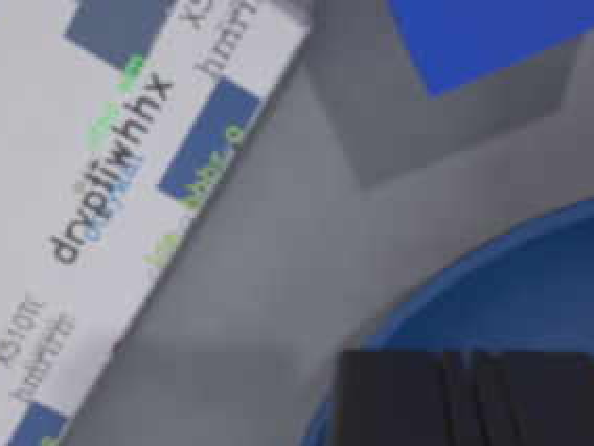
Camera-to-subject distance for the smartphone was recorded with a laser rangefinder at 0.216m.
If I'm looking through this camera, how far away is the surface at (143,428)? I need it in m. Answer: around 0.218 m
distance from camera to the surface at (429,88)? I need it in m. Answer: around 0.123 m
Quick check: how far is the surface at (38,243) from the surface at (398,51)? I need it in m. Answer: around 0.095 m
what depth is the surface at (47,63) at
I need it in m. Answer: around 0.161 m
